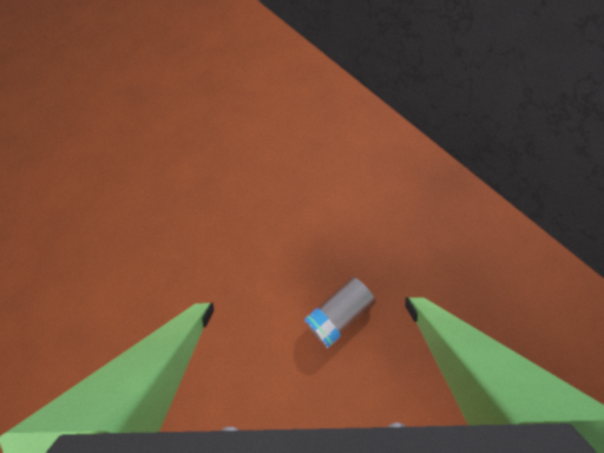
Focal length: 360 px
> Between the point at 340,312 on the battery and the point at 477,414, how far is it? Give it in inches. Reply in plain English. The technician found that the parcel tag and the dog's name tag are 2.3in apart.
Straight-line distance, the point at 340,312 on the battery to the point at 477,414: 8.8in.
